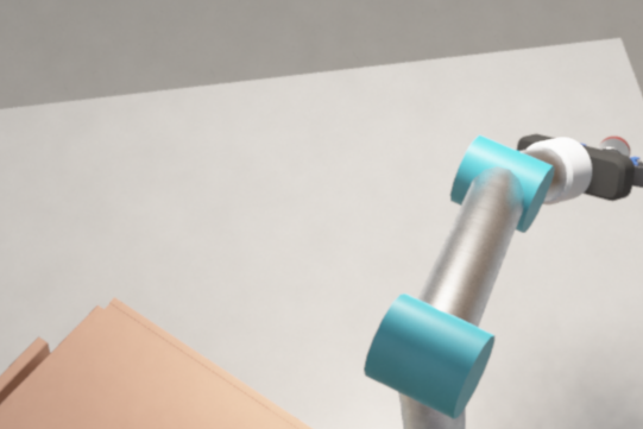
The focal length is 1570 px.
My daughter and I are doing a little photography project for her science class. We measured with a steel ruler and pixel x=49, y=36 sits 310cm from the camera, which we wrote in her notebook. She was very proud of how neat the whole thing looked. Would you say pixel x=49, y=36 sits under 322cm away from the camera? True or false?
true
